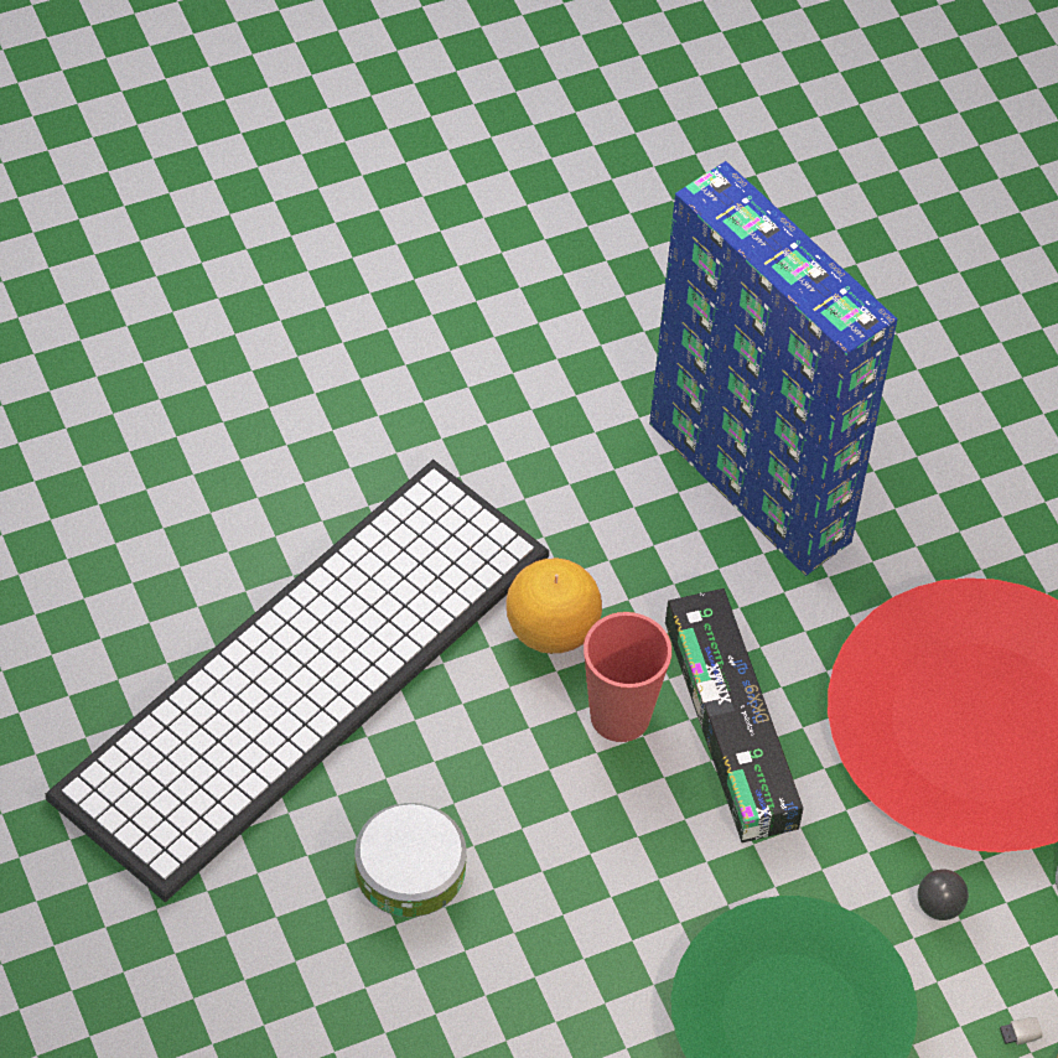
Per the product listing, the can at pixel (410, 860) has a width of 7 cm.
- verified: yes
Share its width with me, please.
7 cm
